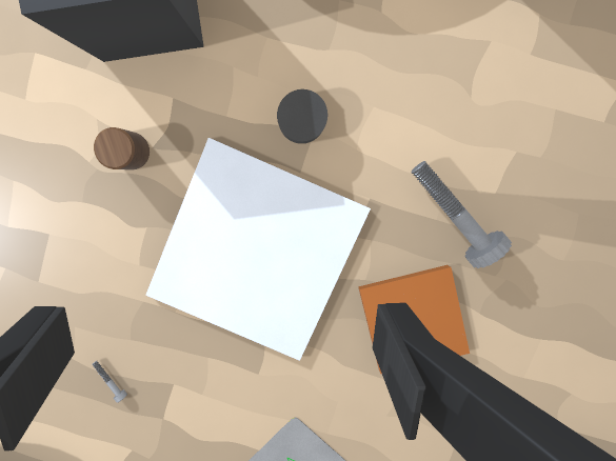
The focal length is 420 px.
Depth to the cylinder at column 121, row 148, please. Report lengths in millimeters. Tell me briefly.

The camera is 214 mm from the cylinder at column 121, row 148.

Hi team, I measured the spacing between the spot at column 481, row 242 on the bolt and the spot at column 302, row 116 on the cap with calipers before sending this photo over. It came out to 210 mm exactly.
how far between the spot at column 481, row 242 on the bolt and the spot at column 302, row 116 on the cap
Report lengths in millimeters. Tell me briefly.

You said it's 210 mm.

